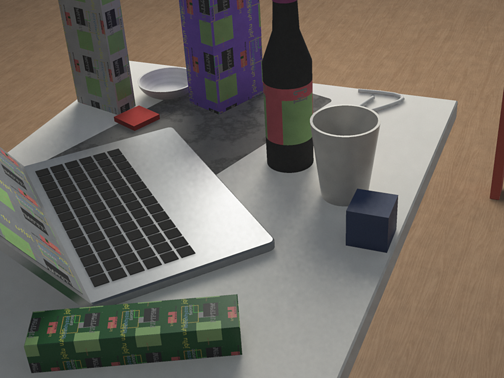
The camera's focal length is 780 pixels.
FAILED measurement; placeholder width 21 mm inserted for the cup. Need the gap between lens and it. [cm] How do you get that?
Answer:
Actual span ≈ 6.9 cm
Opposite edges: (314, 149), (374, 160)
Span in the image = sqrt((374 - 314)^2 + (160 - 149)^2) = 61 px
Distance = focal length * actual span / span in the image = 780 * 6.9 / 61 = 88.2 cm
